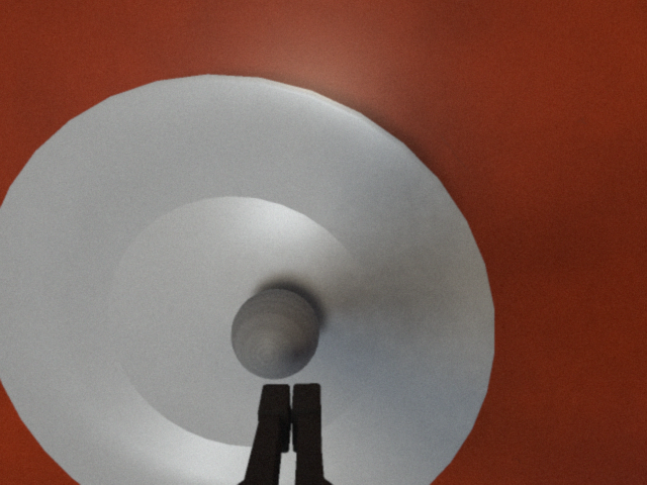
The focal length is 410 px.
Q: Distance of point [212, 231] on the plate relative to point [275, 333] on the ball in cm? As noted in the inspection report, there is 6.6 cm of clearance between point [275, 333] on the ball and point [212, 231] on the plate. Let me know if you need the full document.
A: 6.6
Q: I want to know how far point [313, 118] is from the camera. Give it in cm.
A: 18
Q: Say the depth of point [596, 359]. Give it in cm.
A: 22.1
